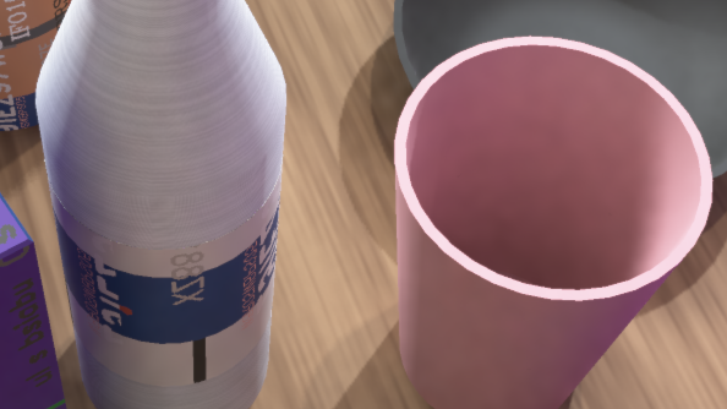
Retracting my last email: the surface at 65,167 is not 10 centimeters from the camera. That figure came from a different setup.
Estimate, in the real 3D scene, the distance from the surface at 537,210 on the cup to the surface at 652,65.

approx. 11.1 centimeters

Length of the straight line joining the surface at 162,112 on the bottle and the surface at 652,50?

approx. 27.6 centimeters

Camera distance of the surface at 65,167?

approx. 33.6 centimeters

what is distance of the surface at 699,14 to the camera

approx. 54.4 centimeters

